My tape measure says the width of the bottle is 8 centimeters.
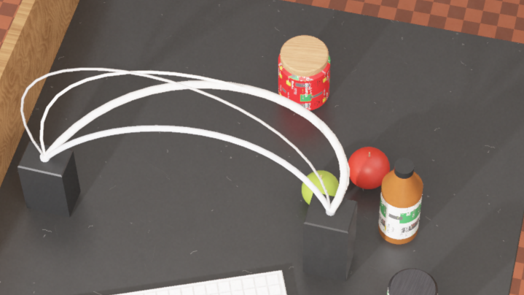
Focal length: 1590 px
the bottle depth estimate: 311 centimeters
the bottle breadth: 8 centimeters
